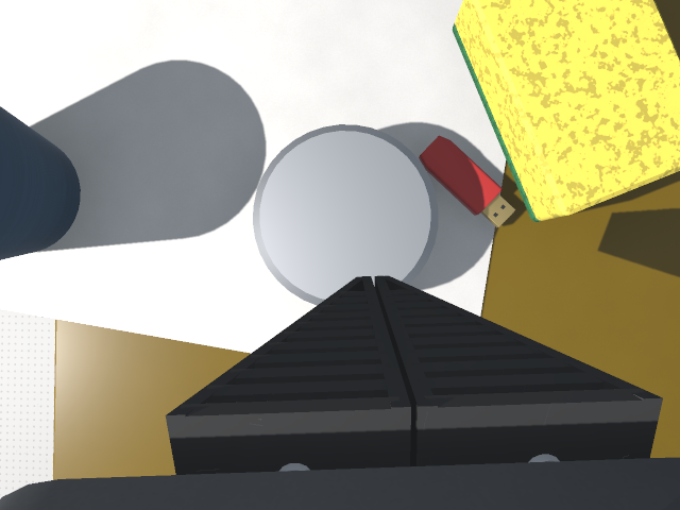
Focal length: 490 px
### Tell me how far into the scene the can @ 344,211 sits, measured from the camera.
21.8 cm from the camera.

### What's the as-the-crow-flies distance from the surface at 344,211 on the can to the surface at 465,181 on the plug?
Looks like 6.7 cm.

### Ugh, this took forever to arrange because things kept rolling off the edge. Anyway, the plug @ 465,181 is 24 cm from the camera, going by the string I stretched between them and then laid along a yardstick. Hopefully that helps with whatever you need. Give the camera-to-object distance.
The depth is 24 cm.

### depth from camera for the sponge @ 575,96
20.8 cm from the camera.

